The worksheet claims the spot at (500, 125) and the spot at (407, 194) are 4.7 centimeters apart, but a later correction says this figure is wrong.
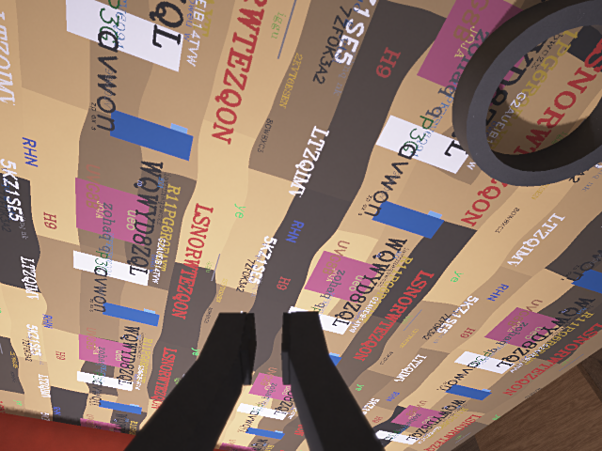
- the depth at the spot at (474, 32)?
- 18.6 centimeters
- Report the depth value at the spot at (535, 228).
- 26 centimeters
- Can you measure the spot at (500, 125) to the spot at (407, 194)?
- 7 centimeters
